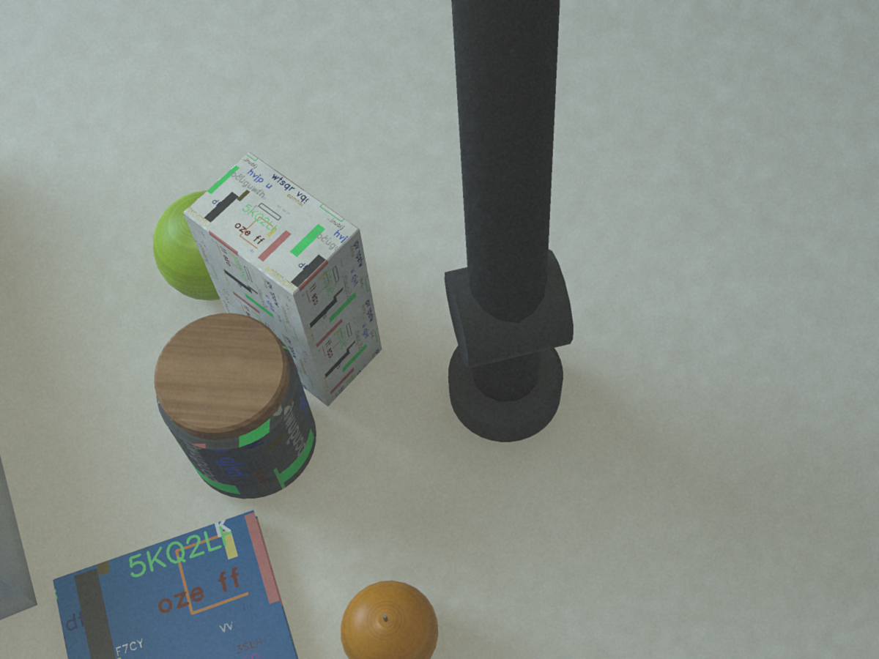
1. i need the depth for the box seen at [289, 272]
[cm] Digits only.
64.4
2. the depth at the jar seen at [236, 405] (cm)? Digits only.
65.5
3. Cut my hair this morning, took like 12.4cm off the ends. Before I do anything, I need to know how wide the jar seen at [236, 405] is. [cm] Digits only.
8.3
